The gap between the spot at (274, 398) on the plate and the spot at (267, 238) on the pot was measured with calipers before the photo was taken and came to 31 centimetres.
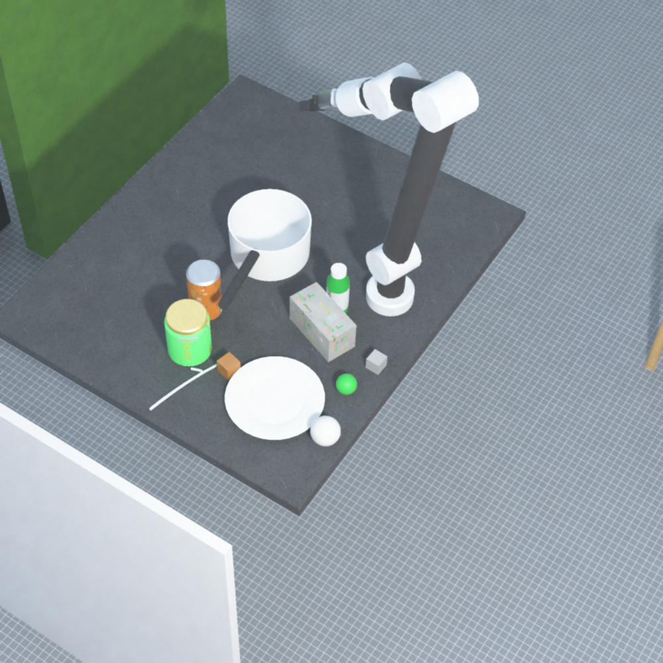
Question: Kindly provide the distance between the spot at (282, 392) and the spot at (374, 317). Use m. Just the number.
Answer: 0.2

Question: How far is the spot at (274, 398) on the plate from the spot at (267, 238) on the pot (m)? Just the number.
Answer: 0.31

